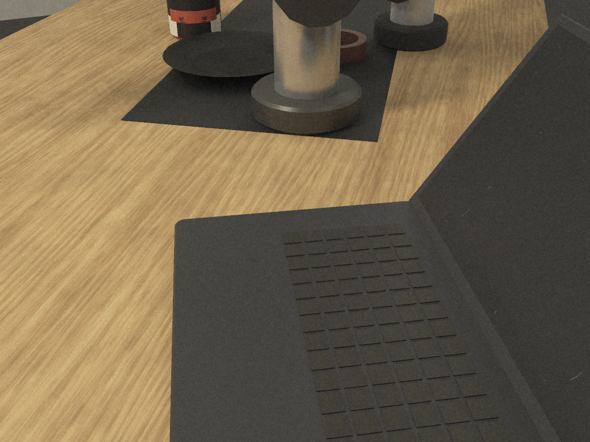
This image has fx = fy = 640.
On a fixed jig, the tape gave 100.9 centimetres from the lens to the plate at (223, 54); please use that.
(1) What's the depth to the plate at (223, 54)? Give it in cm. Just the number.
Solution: 100.9
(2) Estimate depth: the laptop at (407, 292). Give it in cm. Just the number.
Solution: 51.1
